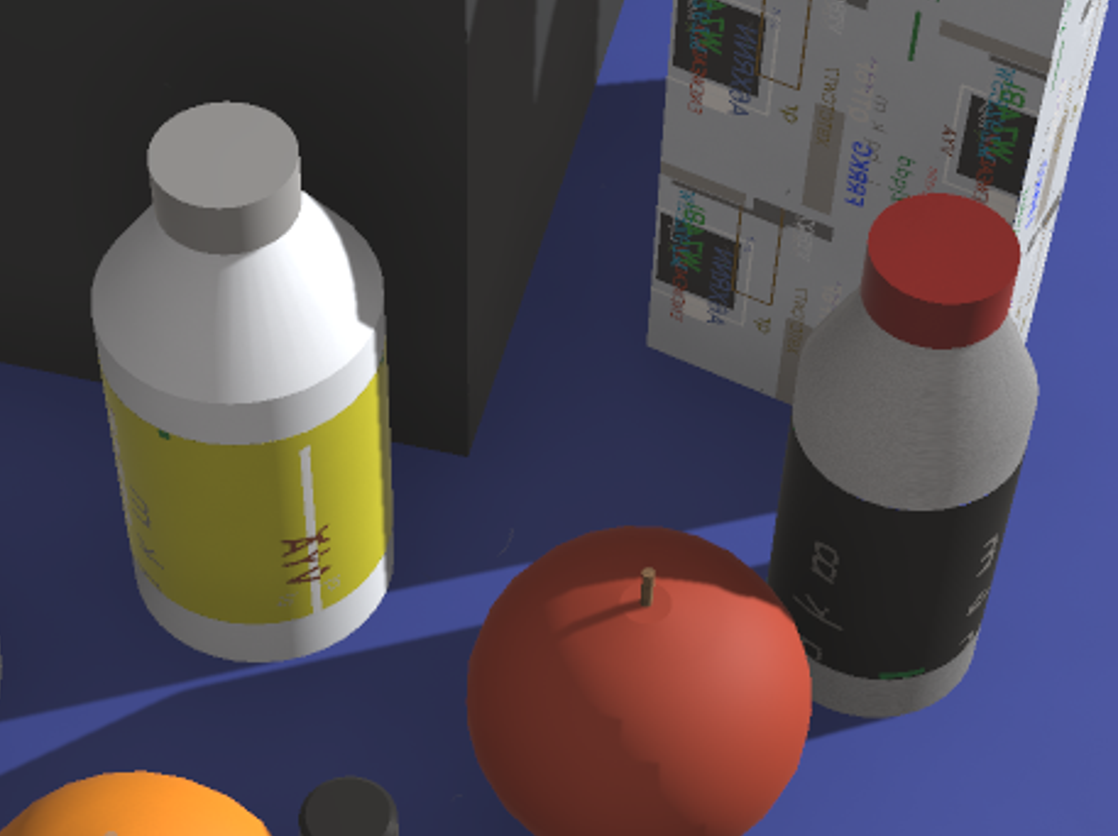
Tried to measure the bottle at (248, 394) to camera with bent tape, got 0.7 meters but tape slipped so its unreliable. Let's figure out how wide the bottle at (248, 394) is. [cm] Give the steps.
Distance from the camera ≈ 57.2 cm
Opposite edges: (103, 390), (384, 374)
Apparent size = √((384 − 103)² + (390 − 374)²) = 281 px
Focal length ≈ 2720 px
Actual size = distance from the camera × apparent size ÷ focal length = 57.2 × 281 ÷ 2720 = 5.9 cm
